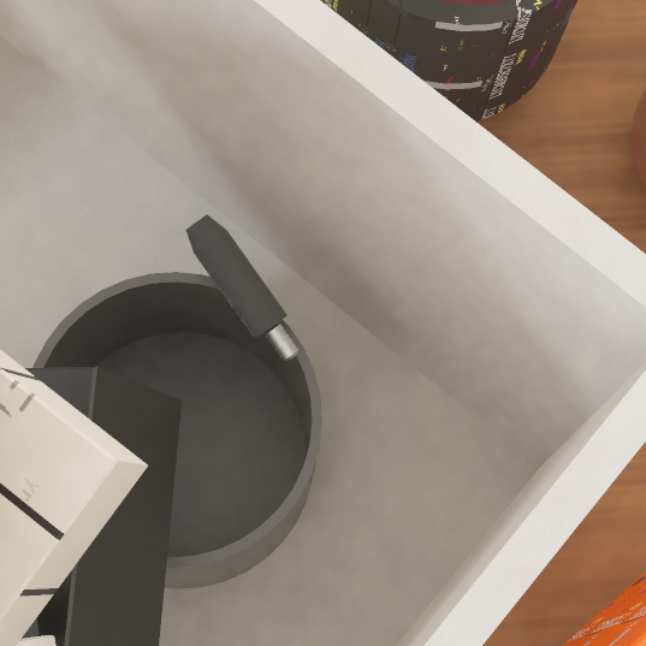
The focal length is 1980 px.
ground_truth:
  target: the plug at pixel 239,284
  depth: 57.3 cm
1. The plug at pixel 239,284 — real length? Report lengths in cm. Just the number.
4.8
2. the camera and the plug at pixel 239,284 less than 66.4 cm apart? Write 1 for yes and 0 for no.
1
